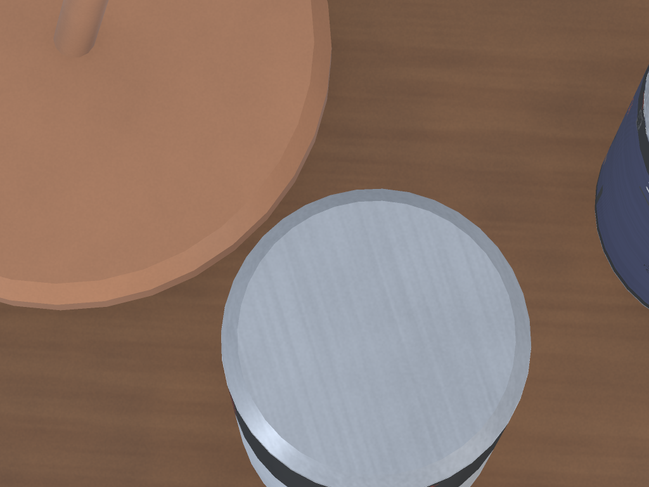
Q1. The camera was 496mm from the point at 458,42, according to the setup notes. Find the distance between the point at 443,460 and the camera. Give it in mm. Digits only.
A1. 391

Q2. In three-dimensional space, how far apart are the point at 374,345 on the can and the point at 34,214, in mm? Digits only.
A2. 108

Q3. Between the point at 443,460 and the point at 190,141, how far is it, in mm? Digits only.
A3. 116

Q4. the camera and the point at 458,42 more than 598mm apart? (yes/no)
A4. No.

